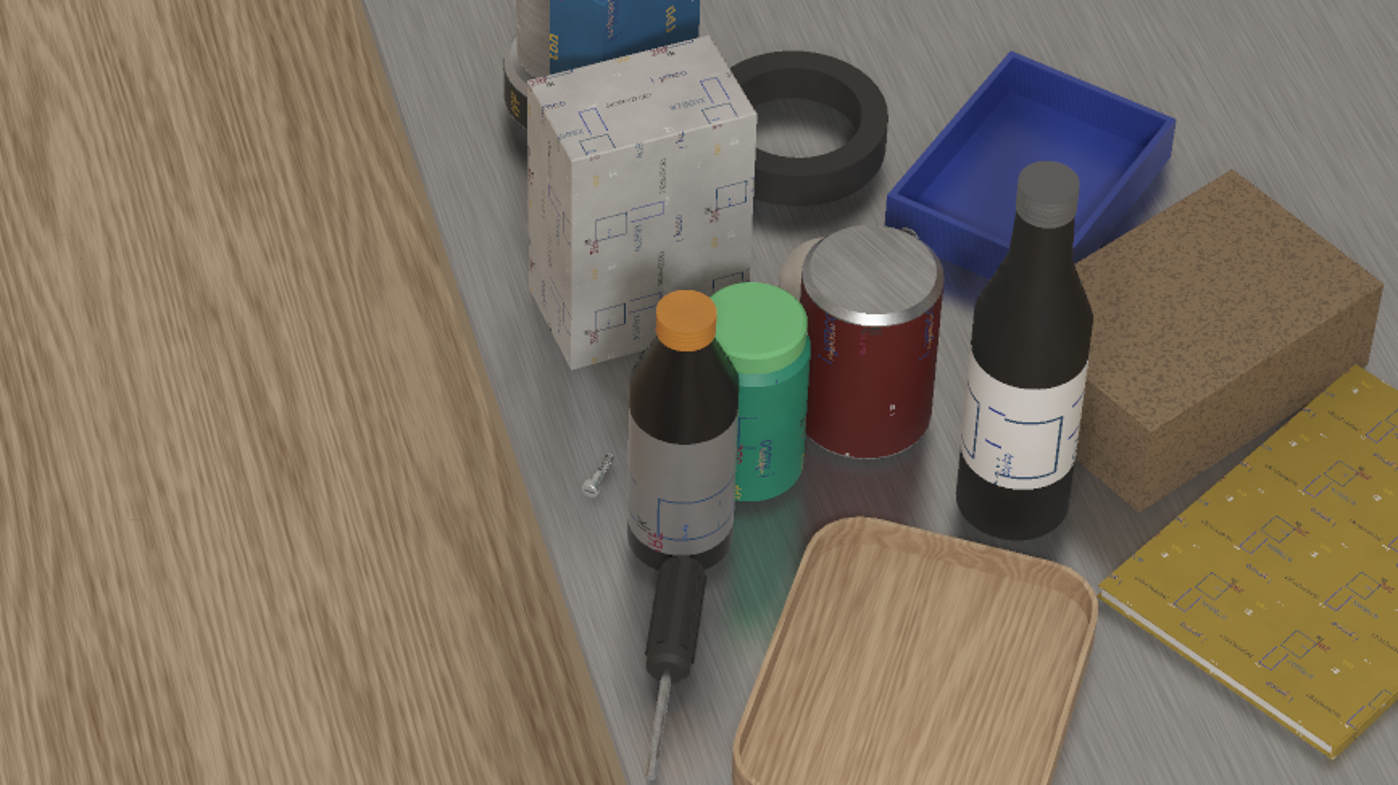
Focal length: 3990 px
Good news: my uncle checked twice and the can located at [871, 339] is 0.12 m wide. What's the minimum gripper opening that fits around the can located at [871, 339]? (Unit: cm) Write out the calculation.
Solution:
Physical size ≈ 12.0 cm, as given
Answer: 12.0 cm
